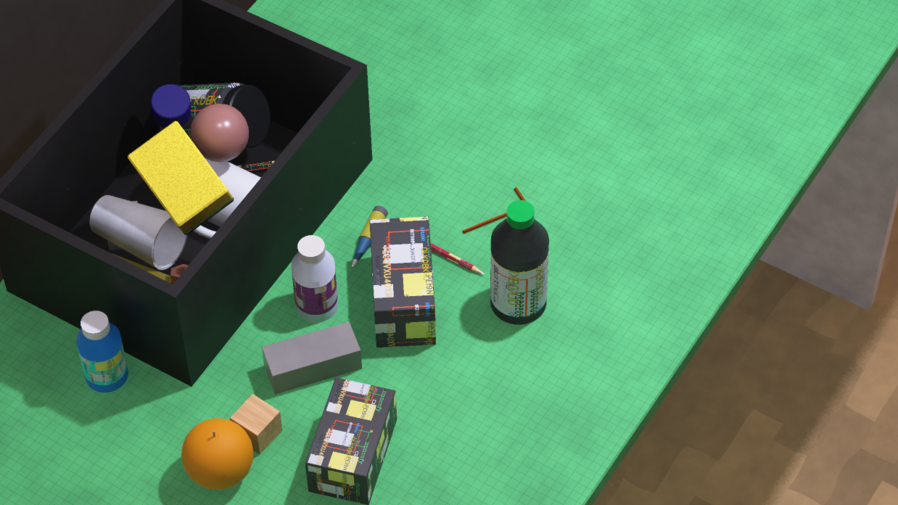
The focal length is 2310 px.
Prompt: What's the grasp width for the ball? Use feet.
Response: 0.2

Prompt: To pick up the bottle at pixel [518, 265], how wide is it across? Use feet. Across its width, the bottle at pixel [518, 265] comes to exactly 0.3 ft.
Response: 0.3

